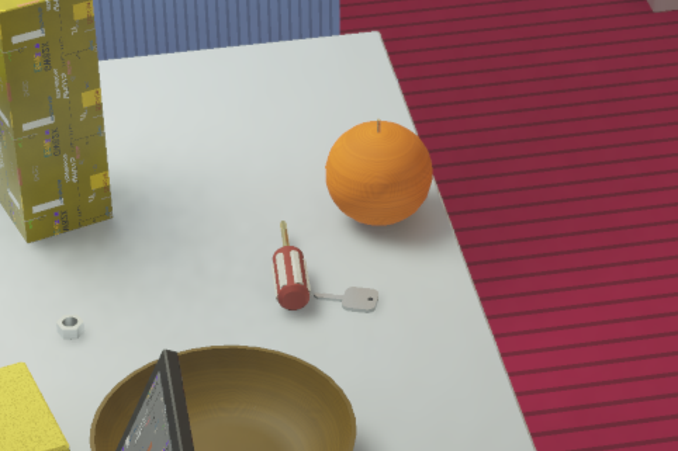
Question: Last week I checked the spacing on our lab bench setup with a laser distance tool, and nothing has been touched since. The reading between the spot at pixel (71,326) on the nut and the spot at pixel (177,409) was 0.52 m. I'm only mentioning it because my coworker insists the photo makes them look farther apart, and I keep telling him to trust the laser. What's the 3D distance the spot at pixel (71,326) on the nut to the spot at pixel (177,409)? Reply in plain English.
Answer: I get 0.52 m.

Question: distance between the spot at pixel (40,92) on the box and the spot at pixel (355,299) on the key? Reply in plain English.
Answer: I get 0.34 m.

